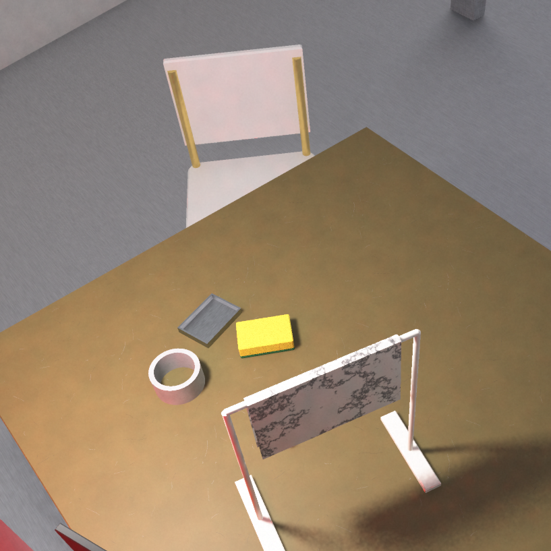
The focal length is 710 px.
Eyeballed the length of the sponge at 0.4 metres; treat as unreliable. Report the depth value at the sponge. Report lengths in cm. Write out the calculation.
True span ≈ 10.5 cm
Opposite edges: (237, 340), (291, 332)
Apparent span = √((291 - 237)² + (340 - 332)²) = 55 px
Depth = focal length × true span / apparent span = 710 × 10.5 / 55 = 135.5 cm
